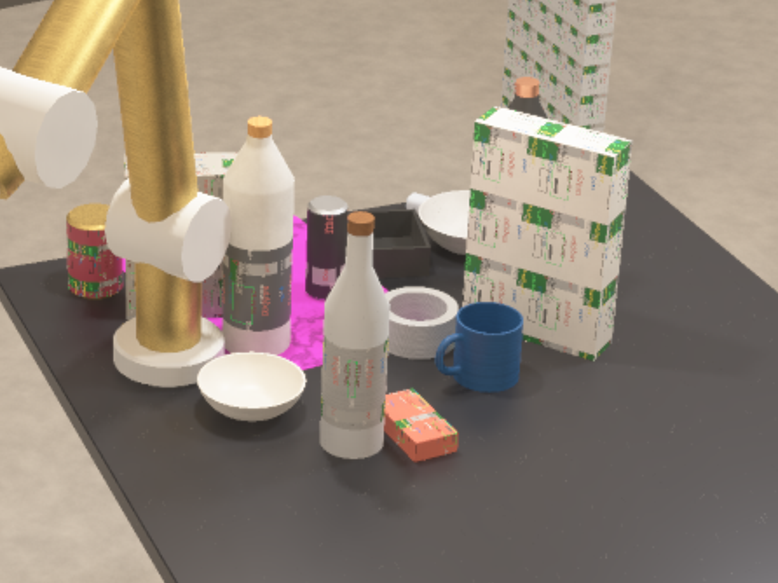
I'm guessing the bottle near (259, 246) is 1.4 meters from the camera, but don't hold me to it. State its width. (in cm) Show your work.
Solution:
Depth: about 283.0 cm
Edge pixels: (231, 235), (292, 236)
Size in pixels = sqrt((292 - 231)^2 + (236 - 235)^2) = 61 px
Focal length: about 2270 px
Physical size = depth * size in pixels / focal length = 283.0 * 61 / 2270 = 7.6 cm
